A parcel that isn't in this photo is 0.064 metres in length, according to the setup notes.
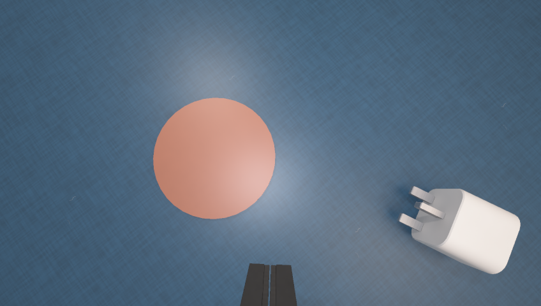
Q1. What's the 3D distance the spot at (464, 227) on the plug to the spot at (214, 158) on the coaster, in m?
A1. 0.176

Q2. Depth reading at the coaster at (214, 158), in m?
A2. 0.214

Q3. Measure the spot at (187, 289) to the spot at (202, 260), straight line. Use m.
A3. 0.024

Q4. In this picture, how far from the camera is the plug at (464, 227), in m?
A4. 0.167

